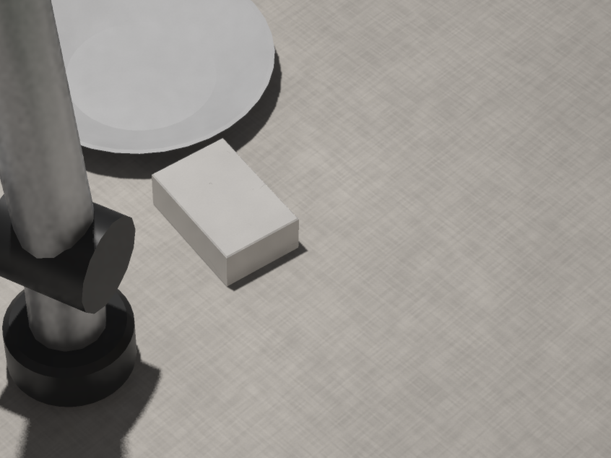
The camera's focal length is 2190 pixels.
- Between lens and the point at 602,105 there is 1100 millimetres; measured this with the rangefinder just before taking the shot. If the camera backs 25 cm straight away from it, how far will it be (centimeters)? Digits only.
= 135
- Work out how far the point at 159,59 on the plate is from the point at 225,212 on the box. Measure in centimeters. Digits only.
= 12.4
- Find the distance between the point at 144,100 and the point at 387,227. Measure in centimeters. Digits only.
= 14.4
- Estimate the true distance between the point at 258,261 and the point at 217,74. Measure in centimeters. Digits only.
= 12.6
